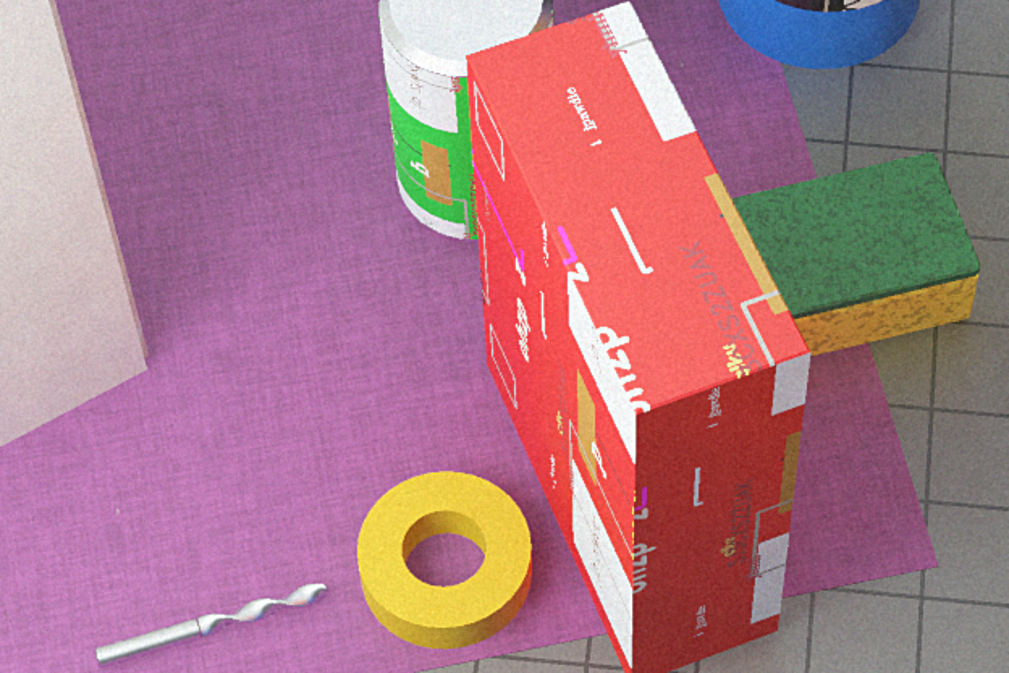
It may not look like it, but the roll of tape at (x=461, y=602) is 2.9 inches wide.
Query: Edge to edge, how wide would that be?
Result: 2.9 inches.
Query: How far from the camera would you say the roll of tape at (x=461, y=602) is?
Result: Around 48.5 inches.
